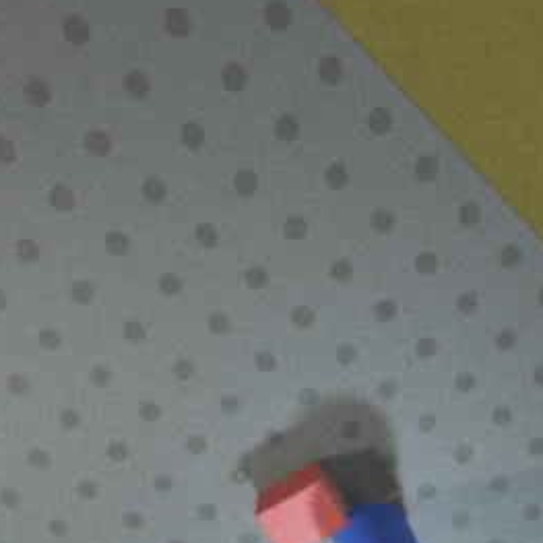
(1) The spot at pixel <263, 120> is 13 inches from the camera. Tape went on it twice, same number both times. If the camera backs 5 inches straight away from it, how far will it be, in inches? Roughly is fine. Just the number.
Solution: 18
